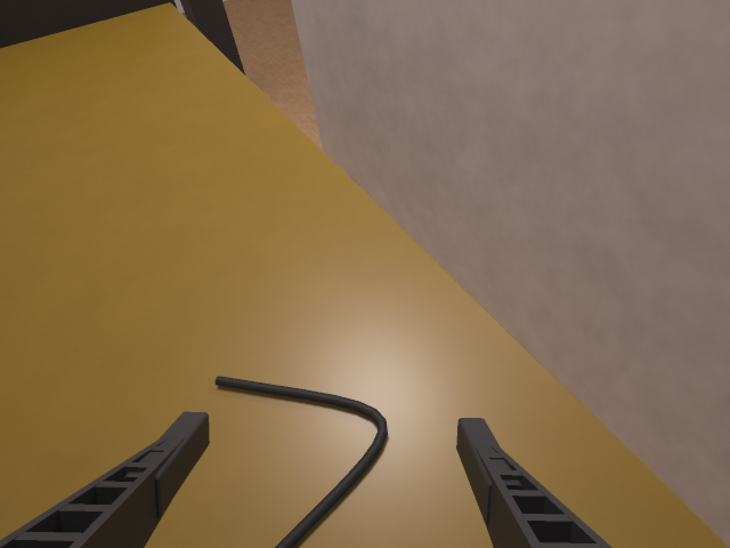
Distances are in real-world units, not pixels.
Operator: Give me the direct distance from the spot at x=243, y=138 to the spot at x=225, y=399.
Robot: About 14.8 inches.
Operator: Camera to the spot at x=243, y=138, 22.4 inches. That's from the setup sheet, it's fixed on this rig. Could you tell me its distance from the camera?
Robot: 22.4 inches.
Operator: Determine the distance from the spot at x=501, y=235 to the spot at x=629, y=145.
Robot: About 12.9 inches.
